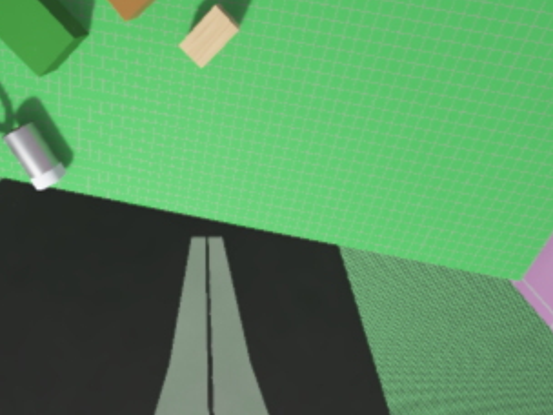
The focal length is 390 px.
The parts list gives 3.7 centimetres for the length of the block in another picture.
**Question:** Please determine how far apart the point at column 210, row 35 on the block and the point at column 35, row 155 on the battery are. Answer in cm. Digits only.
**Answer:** 20.2

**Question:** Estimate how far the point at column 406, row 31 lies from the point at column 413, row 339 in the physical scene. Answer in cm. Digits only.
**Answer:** 133

